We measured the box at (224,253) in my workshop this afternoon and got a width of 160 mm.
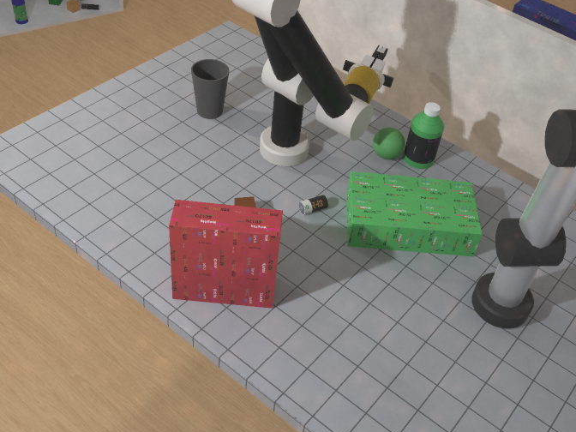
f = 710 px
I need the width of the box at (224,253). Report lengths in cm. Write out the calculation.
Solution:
Physical span: about 16.0 cm, as given
So the width is 16.0 cm.
